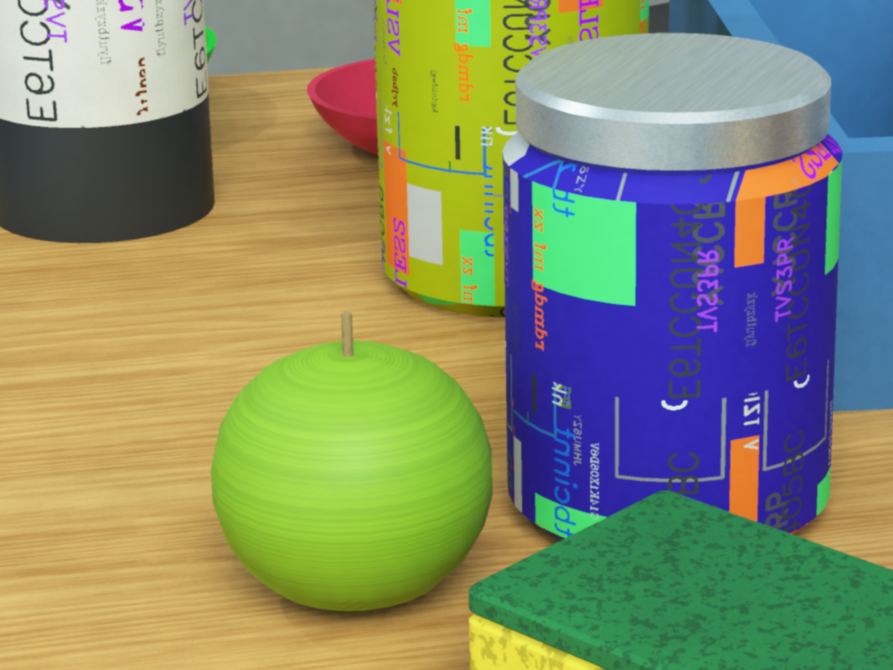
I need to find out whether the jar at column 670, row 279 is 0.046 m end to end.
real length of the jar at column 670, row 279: 0.118 m.
